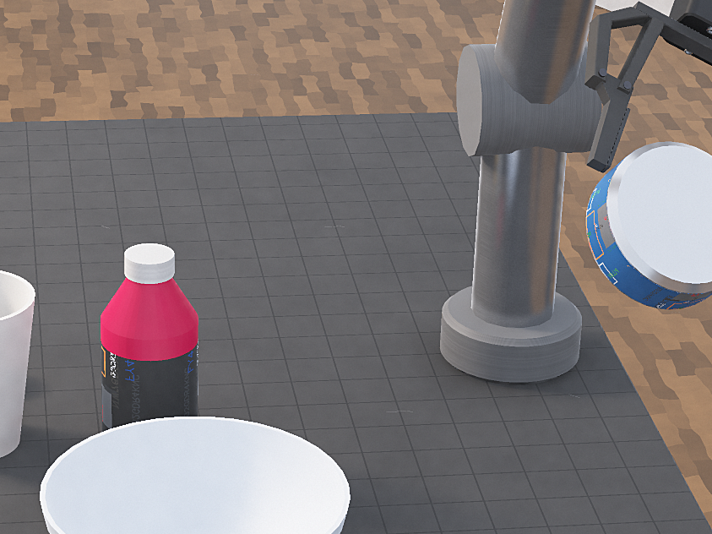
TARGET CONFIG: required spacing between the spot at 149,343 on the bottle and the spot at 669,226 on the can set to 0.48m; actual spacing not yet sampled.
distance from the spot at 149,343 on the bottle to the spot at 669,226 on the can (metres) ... 0.35
